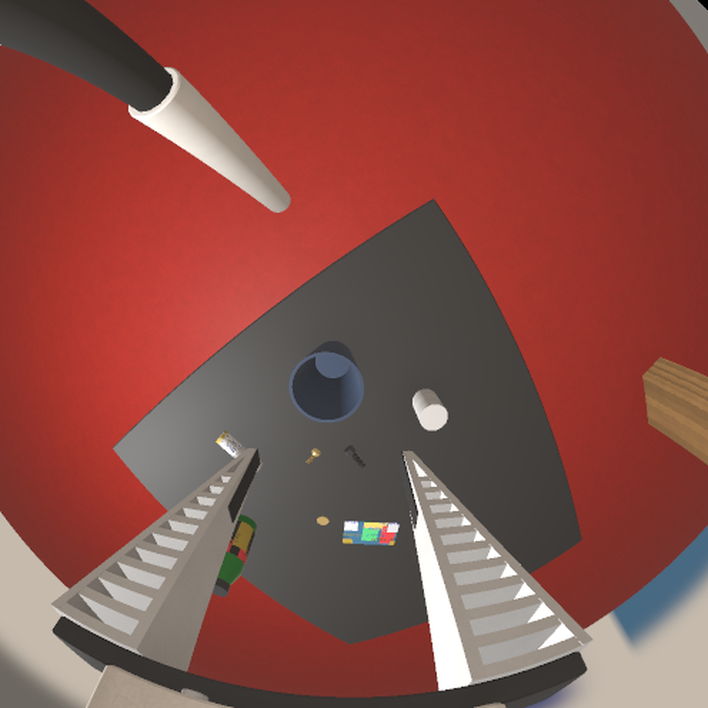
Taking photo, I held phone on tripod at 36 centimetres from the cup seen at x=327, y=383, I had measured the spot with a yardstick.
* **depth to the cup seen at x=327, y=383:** 36 centimetres.
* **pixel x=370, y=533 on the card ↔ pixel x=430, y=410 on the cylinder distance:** 25 centimetres.
